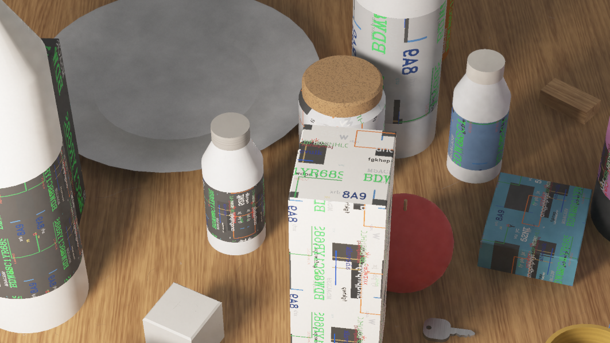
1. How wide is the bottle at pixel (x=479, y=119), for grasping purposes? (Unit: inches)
About 1.8 inches.
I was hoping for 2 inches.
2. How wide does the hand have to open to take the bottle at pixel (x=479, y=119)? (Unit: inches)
About 1.8 inches.
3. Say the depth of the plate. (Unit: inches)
About 47.9 inches.
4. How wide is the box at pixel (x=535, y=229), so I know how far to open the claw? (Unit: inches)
About 2.9 inches.
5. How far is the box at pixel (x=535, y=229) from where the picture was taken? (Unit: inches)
About 40.2 inches.
